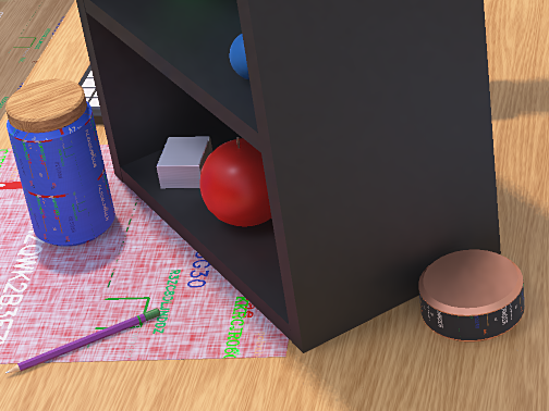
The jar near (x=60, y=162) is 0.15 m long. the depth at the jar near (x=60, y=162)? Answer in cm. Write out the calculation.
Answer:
Physical size ≈ 15.0 cm (as stated)
Edges: (40, 80), (77, 244)
Size in the image = √((77 - 40)² + (244 - 80)²) = 168 px
Focal length ≈ 1630 px
Depth = focal length × physical size / size in the image = 1630 × 15.0 / 168 = 145.5 cm
